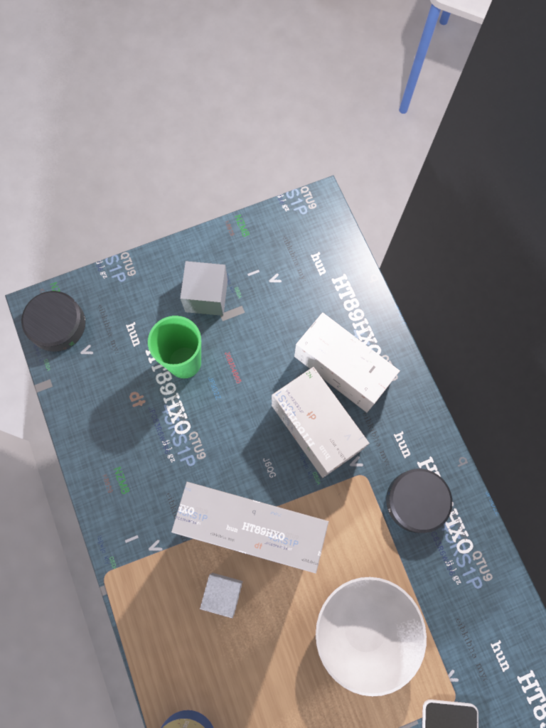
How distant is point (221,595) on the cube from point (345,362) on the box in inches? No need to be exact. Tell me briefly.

Around 14 inches.

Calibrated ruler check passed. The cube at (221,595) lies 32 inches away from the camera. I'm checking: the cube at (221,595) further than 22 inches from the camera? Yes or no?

Yes

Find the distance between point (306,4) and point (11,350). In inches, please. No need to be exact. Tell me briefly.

Straight line: 59 inches.

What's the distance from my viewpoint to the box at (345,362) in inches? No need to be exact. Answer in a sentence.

The depth is 34 inches.

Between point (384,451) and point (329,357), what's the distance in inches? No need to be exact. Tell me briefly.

6 inches

